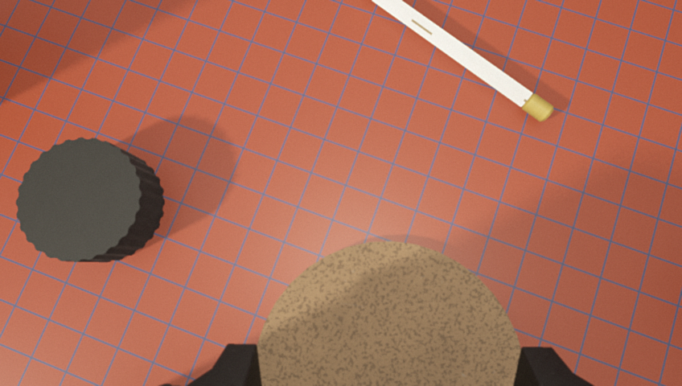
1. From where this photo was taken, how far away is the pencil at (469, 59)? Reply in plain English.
Somewhere near 175 millimetres.
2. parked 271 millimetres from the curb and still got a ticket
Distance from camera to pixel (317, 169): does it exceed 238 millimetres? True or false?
False
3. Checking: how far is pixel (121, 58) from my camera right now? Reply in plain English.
It's about 186 millimetres away.
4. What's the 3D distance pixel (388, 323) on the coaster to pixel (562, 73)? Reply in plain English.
I'd say 126 millimetres.
